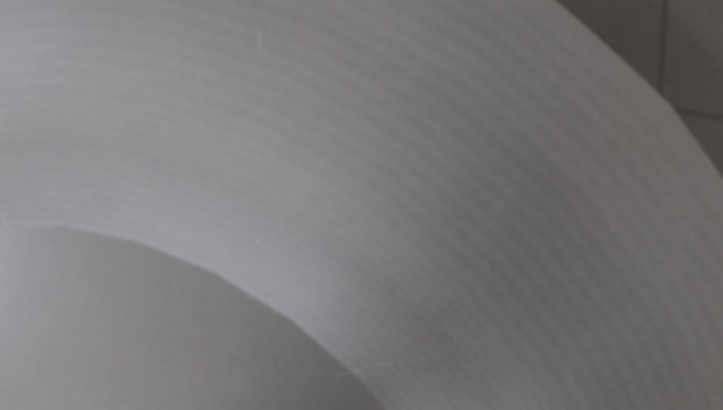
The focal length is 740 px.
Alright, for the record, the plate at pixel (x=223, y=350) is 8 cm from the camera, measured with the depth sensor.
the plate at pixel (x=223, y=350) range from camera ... 8 cm
